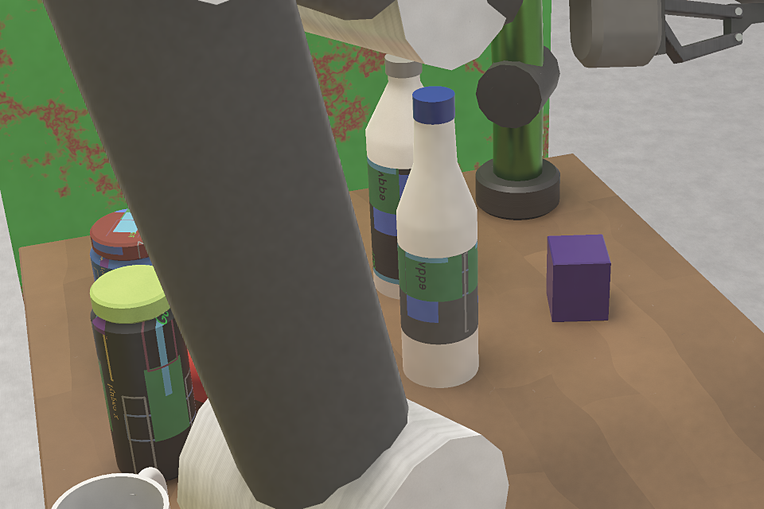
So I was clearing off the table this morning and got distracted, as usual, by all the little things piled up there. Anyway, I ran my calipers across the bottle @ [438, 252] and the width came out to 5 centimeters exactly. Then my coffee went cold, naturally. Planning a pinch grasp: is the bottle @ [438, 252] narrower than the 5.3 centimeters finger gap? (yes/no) yes
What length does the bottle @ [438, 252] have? 20.1 centimeters
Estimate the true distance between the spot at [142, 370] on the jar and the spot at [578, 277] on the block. 32.2 centimeters
